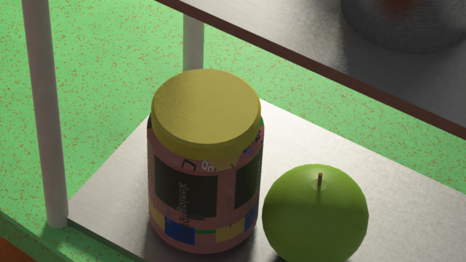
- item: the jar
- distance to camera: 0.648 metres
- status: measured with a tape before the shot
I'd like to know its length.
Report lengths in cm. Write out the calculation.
Distance from the camera = 64.8 cm, as given
Edges: (205, 68), (205, 253)
Apparent span = 253 − 68 = 185 px
Focal length ≈ 1310 px
Actual span = distance from the camera × apparent span / focal length = 64.8 × 185 / 1310 = 9.2 cm
